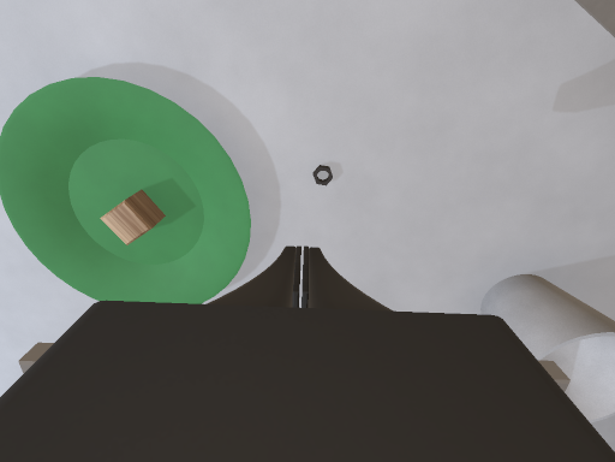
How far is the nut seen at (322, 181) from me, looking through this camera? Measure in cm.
23.6
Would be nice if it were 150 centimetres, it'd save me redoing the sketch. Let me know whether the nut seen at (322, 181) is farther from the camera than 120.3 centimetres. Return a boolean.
false
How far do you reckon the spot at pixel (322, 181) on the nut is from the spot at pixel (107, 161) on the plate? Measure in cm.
15.9
